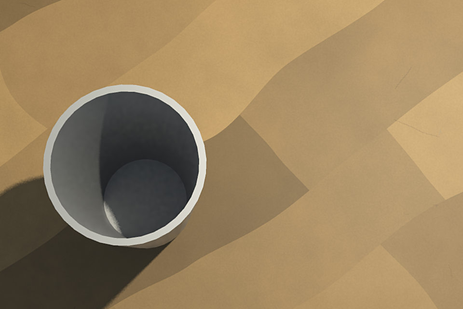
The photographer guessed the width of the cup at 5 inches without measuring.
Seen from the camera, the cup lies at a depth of 25 inches.
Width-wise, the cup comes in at 3 inches.
